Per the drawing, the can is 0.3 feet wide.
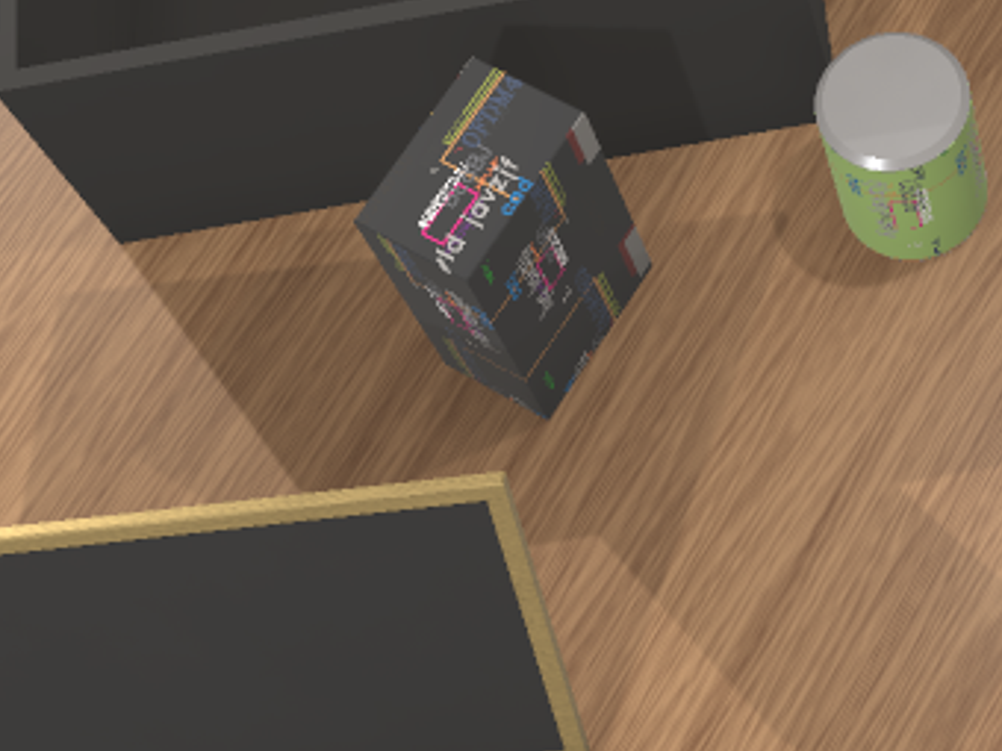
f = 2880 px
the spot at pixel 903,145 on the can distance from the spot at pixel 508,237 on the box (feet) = 0.8
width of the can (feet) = 0.3
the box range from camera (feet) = 5.6
